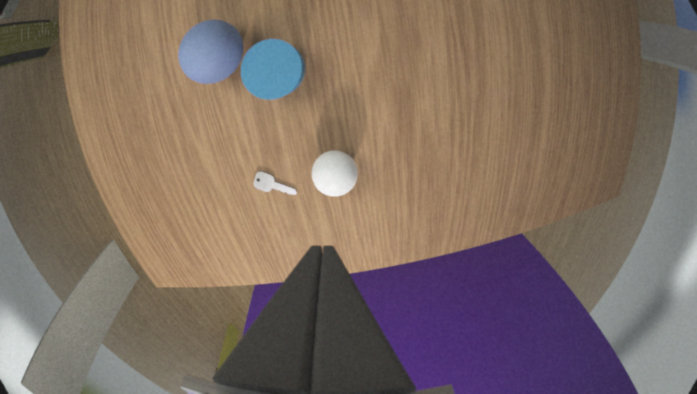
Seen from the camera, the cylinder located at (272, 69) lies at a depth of 16.8 cm.
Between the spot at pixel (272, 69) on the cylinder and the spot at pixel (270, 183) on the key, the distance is 11.8 cm.
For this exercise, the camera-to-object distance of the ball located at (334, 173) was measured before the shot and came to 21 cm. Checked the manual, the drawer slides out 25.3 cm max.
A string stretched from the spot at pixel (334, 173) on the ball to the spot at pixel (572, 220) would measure 212.9 cm.
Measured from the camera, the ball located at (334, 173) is 21 cm away.
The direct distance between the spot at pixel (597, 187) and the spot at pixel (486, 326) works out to 44.8 cm.
